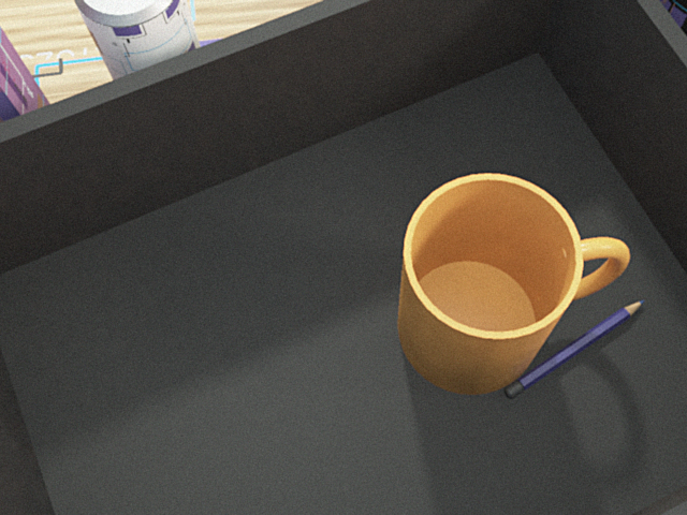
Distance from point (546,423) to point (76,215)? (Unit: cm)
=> Around 29 centimetres.
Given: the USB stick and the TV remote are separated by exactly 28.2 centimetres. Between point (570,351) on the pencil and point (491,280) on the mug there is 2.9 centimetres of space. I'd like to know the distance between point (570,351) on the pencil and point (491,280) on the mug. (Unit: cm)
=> 2.9 centimetres.
